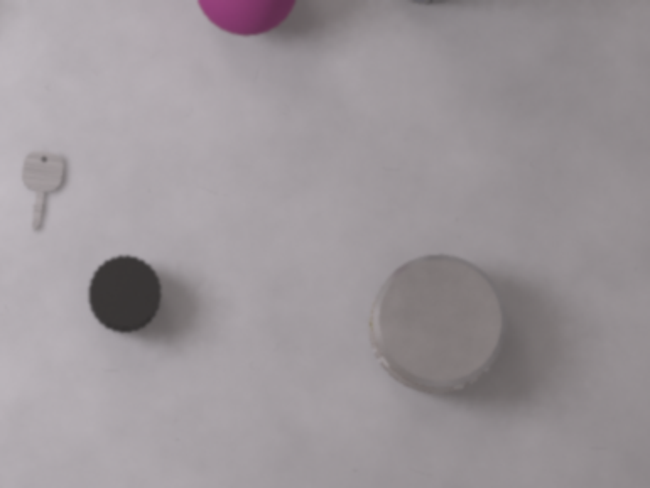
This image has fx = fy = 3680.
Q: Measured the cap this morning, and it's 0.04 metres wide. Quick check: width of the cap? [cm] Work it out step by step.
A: Physical size: about 4.0 cm, as given
Answer: 4.0 cm
